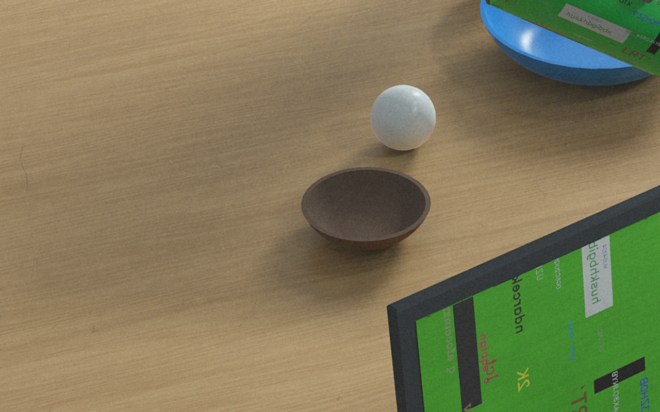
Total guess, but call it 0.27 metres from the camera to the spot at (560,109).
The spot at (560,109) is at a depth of 1.66 metres.
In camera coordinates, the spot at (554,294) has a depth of 1.2 metres.
